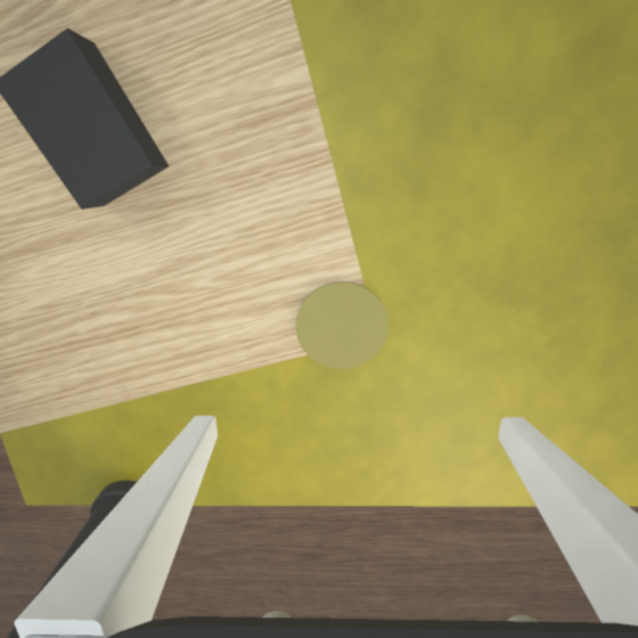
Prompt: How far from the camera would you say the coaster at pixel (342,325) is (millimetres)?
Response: 400

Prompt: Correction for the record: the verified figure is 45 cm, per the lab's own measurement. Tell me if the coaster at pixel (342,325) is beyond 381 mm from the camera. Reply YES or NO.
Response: YES.

